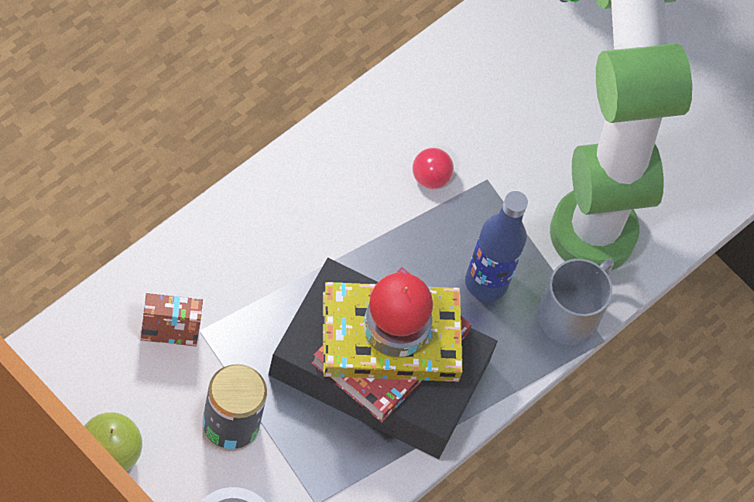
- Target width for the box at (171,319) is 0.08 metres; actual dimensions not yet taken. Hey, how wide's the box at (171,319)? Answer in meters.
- about 0.07 metres
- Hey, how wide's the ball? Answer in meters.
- about 0.06 metres
